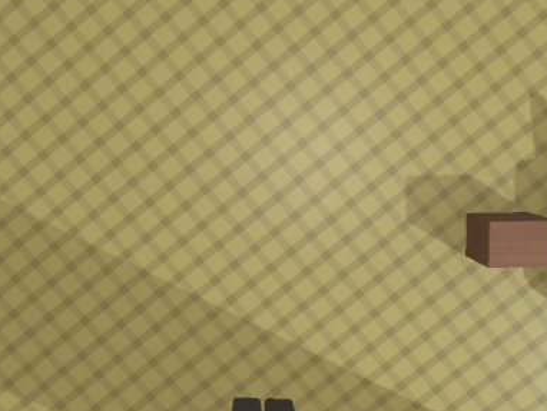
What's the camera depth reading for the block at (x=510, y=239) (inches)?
12.5
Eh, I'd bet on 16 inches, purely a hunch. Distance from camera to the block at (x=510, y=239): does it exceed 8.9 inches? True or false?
True.
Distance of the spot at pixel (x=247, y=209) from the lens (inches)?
13
